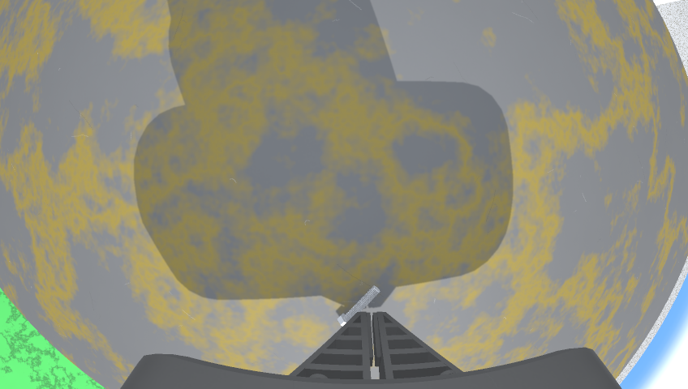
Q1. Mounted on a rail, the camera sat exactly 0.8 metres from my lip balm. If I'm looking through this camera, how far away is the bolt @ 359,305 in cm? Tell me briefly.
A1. The depth is 11.2 centimeters.

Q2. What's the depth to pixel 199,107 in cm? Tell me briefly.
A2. About 9.4 centimeters from the camera.

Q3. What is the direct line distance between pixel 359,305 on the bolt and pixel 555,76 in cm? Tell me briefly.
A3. That's roughly 14.5 centimeters.

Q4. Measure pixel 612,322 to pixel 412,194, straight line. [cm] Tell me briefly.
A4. 25.7 centimeters or so.

